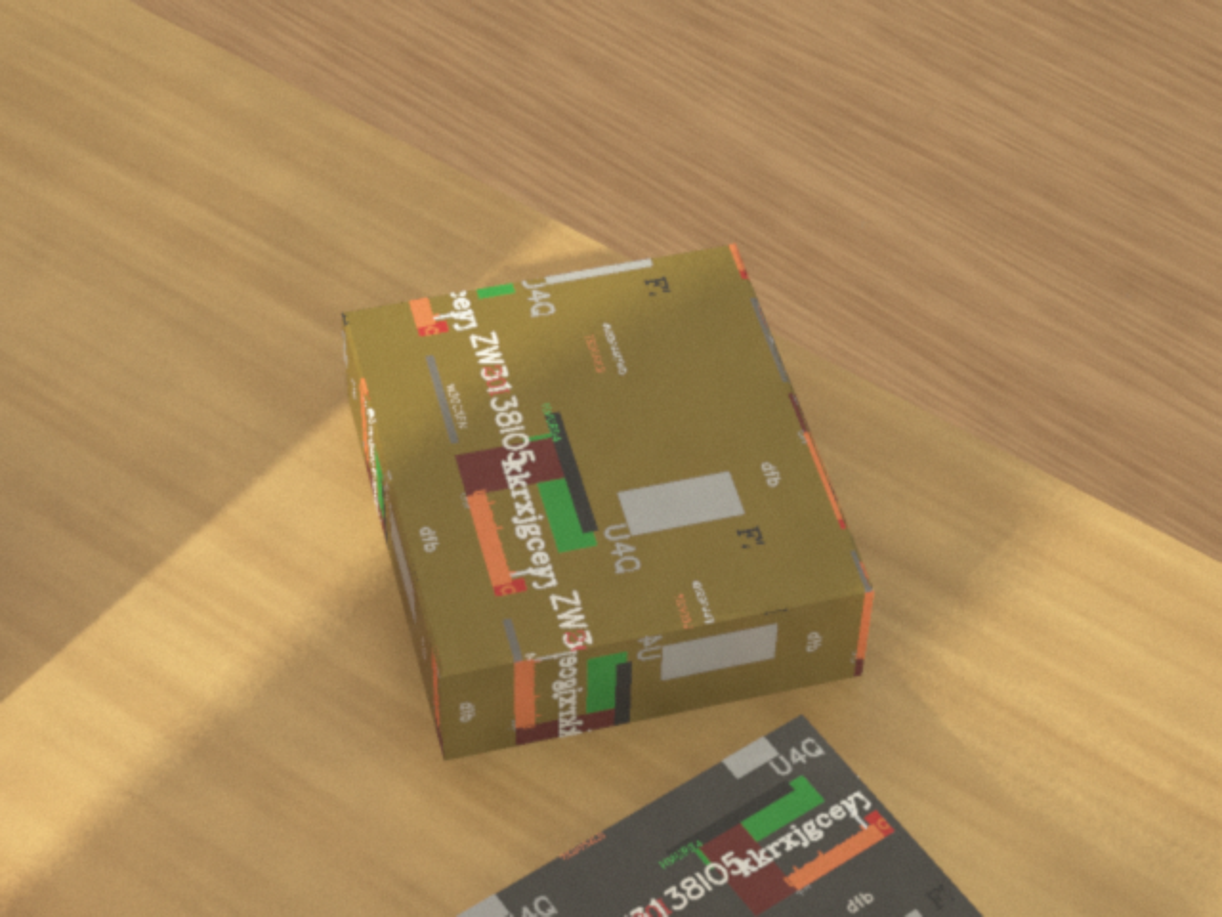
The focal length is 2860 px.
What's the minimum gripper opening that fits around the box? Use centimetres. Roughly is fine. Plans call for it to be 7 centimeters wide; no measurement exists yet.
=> approximately 8 centimeters
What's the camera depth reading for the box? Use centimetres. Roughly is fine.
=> approximately 52 centimeters
